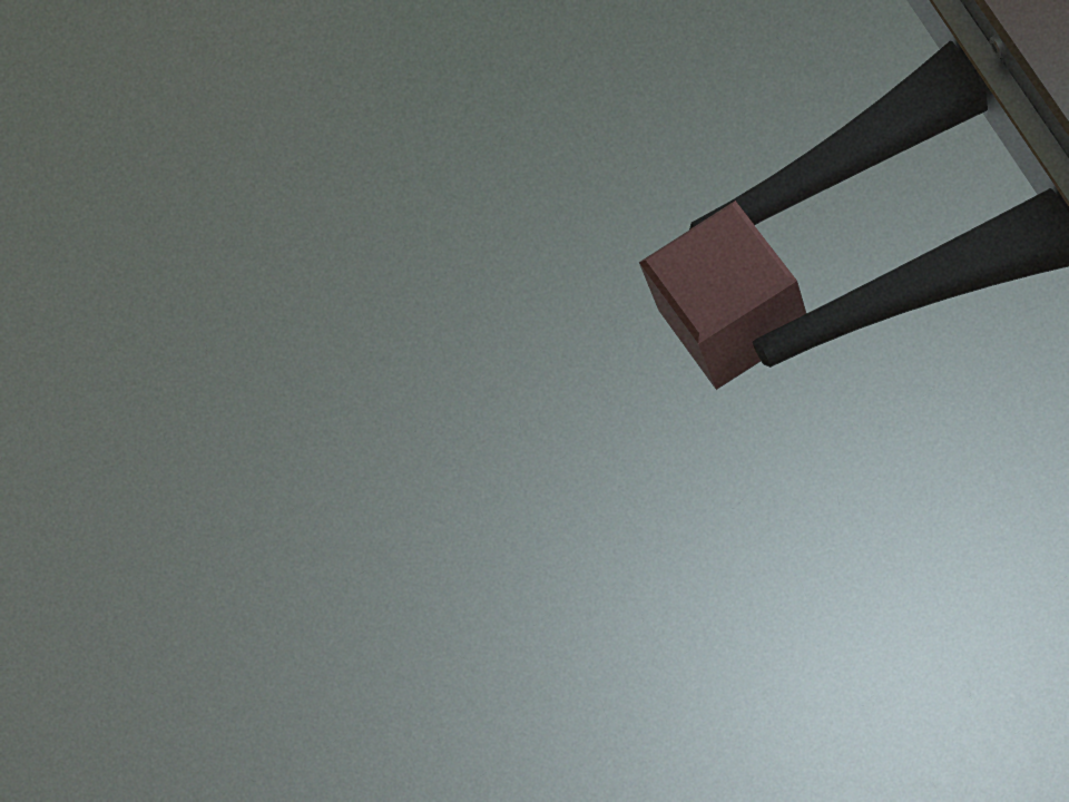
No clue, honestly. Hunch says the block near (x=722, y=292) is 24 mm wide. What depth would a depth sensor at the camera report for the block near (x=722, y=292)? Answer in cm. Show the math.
Actual size ~ 2.8 cm
Edges: (674, 330), (778, 255)
Apparent size = sqrt((778 - 674)**2 + (330 - 255)**2) = 128 px
Focal length ~ 2240 px
Distance = focal length * actual size / apparent size = 2240 * 2.8 / 128 = 49.0 cm
